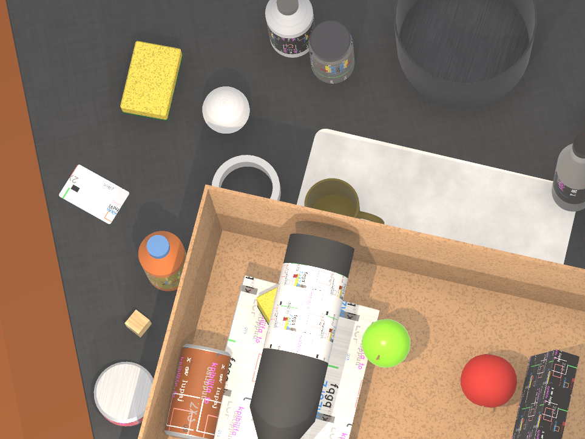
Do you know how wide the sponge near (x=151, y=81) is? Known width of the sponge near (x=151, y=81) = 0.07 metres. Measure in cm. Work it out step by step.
Actual size: about 7.0 cm (as stated)
There's nothing to calculate: the width is 7.0 cm.
